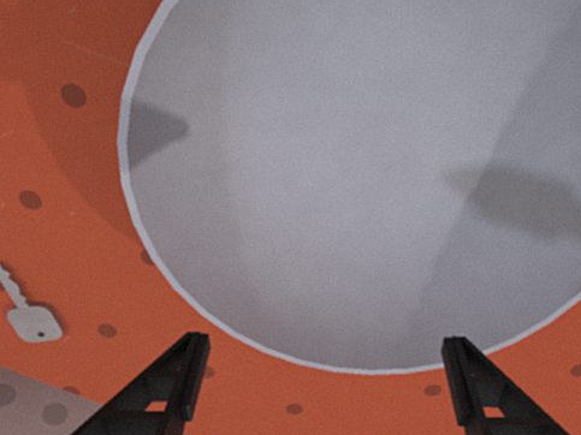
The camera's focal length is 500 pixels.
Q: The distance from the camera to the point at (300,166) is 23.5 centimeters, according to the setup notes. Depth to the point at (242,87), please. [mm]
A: ~209 mm
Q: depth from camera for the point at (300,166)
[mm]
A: 235 mm
